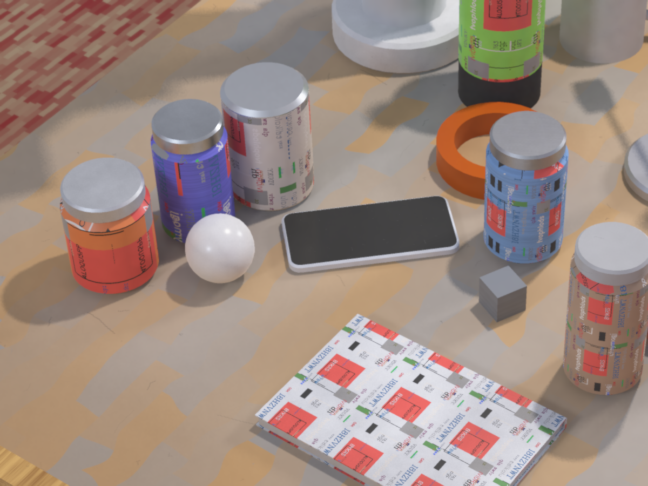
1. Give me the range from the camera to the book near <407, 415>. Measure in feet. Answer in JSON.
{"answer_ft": 4.3}
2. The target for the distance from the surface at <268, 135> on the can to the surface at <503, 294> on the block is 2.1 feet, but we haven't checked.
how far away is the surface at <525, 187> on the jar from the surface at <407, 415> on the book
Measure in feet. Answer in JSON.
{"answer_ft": 0.7}
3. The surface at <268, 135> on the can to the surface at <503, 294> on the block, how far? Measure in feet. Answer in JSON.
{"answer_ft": 0.8}
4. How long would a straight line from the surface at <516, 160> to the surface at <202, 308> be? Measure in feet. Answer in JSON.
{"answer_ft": 0.9}
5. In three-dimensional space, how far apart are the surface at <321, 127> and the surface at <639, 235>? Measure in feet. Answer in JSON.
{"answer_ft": 1.3}
